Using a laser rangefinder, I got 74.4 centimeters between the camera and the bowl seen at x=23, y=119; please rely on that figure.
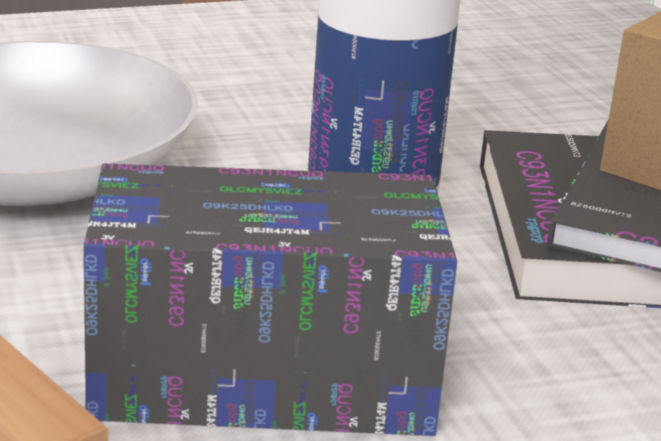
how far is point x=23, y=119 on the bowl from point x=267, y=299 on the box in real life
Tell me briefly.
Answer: 30.2 centimeters
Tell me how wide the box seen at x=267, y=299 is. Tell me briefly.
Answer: 13.1 centimeters
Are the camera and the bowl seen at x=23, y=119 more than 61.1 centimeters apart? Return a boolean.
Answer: True
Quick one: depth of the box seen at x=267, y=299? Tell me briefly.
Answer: 47.5 centimeters.
